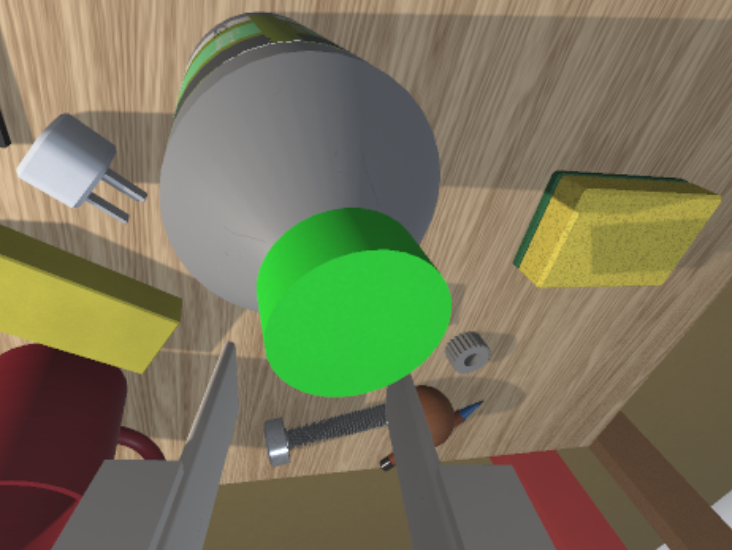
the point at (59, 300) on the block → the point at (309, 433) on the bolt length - 177 millimetres
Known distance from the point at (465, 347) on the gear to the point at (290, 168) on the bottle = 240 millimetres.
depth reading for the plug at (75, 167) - 138 millimetres
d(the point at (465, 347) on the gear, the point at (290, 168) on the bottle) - 240 millimetres
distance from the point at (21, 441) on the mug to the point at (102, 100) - 142 millimetres
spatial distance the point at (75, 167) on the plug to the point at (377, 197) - 123 millimetres
